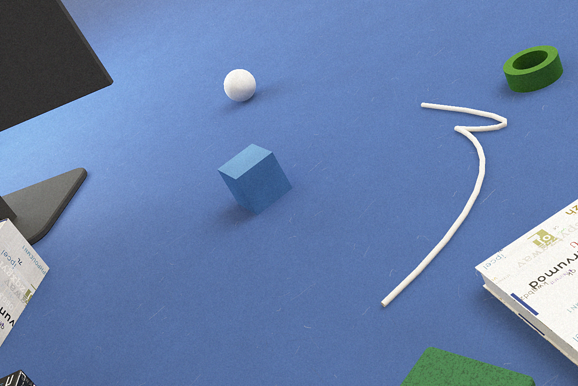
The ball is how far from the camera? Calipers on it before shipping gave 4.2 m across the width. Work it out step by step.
4.2 m can't be right, so I'll go by the picture.
Physical span ≈ 4.2 cm
Endpoints: (228, 96), (251, 74)
Span in pixels = √((251 − 228)² + (96 − 74)²) = 32 px
Focal length ≈ 710 px
Distance = focal length × physical span ÷ span in pixels = 710 × 4.2 ÷ 32 = 93.2 cm
